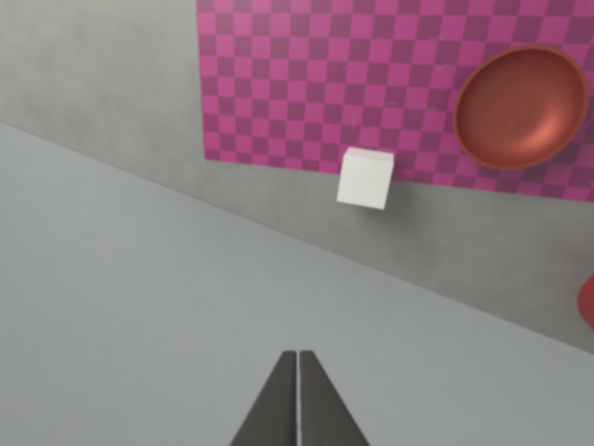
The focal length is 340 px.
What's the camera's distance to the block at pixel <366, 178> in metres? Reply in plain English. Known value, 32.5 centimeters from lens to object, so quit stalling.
That's 0.325 m.
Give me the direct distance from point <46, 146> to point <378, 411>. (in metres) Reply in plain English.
It comes to 2.122 m.
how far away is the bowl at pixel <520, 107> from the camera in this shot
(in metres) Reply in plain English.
0.309 m from the camera.
